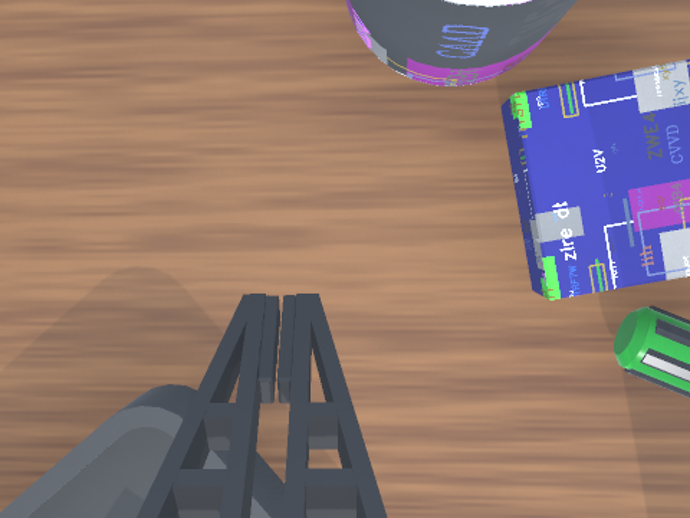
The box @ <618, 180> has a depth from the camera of 229mm.
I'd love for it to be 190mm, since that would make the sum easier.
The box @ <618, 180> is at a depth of 229mm.
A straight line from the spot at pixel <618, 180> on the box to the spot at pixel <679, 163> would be 18mm long.
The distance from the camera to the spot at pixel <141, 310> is 273mm.
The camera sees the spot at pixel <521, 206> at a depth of 254mm.
